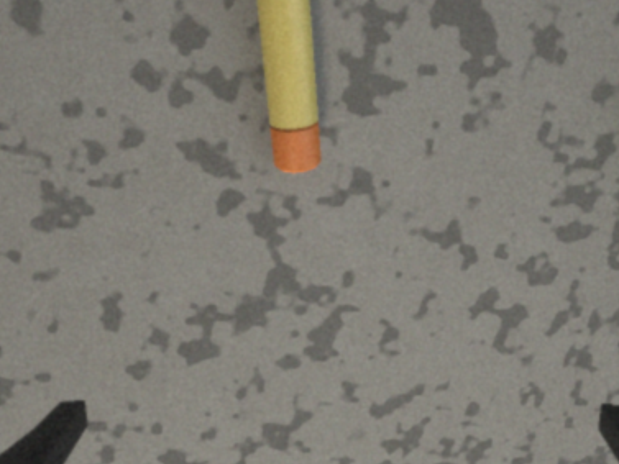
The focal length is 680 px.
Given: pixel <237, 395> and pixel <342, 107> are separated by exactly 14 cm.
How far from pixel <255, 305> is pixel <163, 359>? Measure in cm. 4.7
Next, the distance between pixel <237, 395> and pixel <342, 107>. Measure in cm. 14
